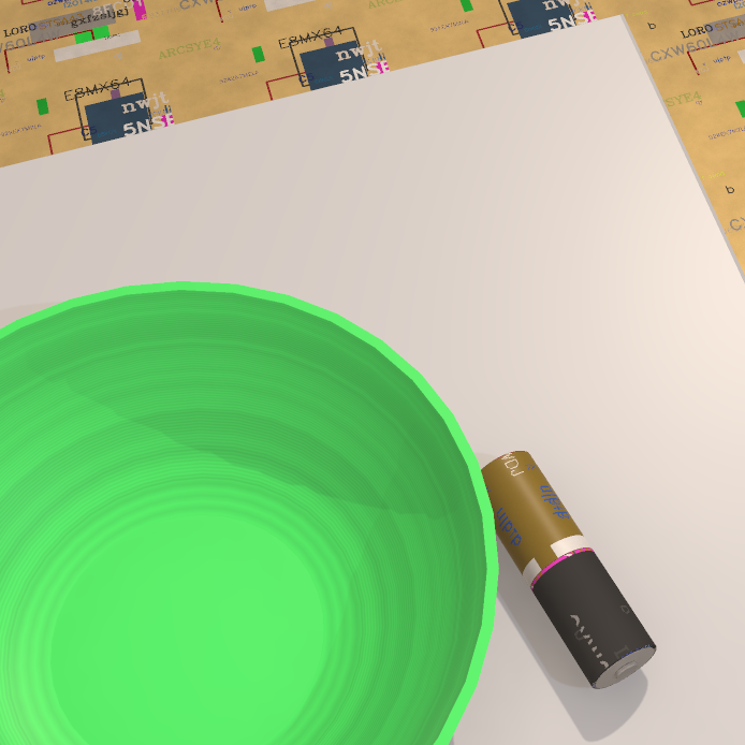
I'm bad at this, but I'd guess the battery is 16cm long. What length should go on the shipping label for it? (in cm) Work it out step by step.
Depth ≈ 39.6 cm
Edges: (493, 460), (629, 674)
Size in the image = √((629 - 493)² + (674 - 460)²) = 254 px
Focal length ≈ 1410 px
Actual size = depth × size in the image / focal length = 39.6 × 254 / 1410 = 7.1 cm
